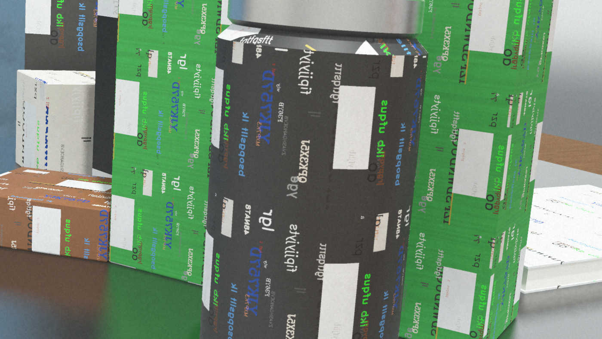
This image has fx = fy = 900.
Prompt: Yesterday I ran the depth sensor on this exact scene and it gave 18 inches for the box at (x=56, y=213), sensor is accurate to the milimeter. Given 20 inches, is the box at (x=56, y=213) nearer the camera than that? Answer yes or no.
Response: yes

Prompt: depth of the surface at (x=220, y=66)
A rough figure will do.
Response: 12 inches

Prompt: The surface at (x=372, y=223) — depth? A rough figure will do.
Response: 12 inches

